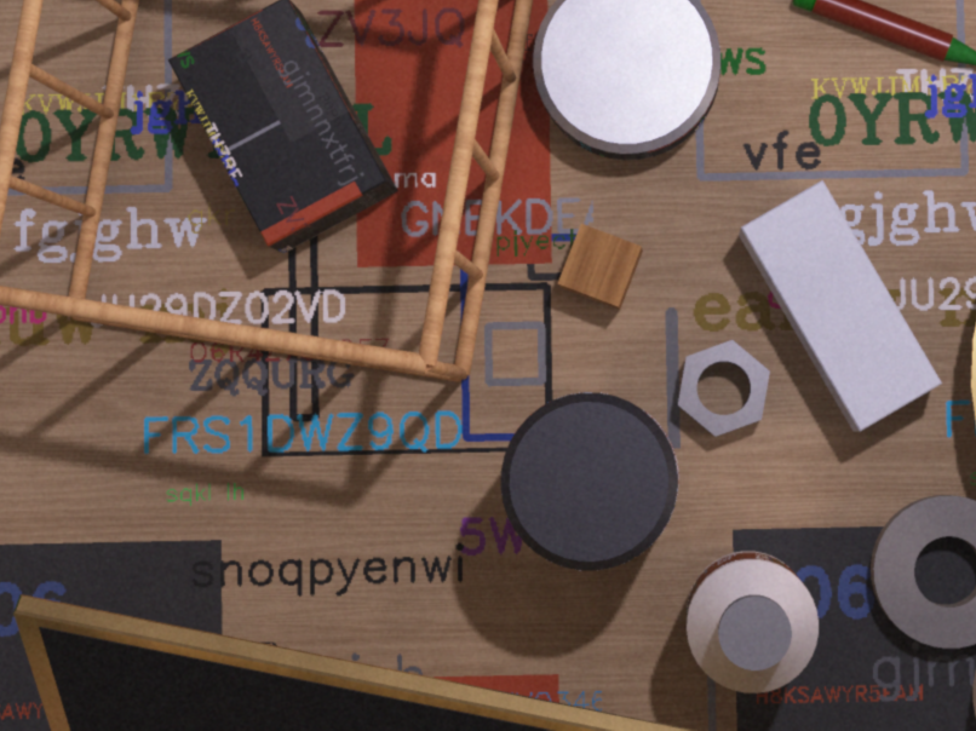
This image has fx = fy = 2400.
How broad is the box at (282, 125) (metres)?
0.062
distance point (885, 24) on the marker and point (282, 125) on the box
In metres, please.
0.278
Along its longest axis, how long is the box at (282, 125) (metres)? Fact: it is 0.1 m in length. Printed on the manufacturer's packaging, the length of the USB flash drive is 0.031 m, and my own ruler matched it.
0.1
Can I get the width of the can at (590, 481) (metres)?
0.072
